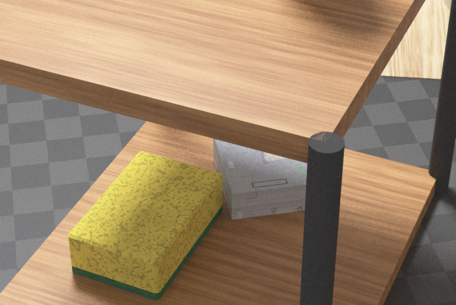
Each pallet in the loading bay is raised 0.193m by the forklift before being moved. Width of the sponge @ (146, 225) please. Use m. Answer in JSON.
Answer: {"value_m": 0.082}
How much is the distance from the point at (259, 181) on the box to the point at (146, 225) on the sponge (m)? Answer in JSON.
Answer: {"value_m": 0.108}
